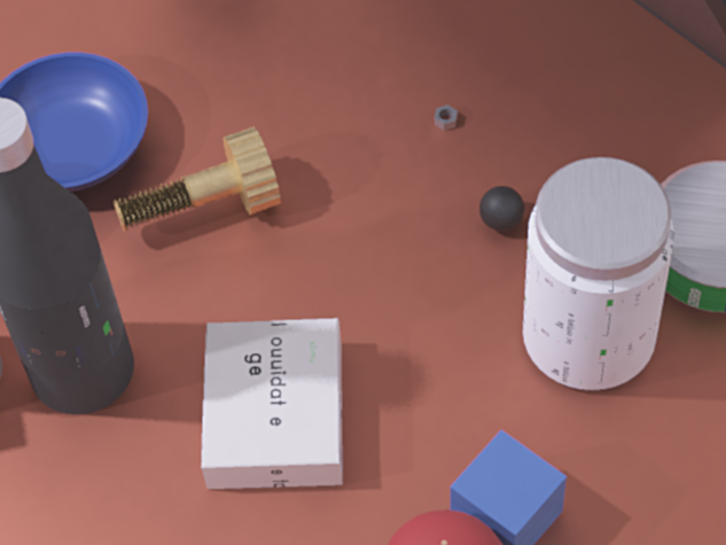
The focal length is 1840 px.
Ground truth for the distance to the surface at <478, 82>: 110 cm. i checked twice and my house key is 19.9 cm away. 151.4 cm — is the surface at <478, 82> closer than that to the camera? yep
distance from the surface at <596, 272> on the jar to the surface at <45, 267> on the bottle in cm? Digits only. 26.5
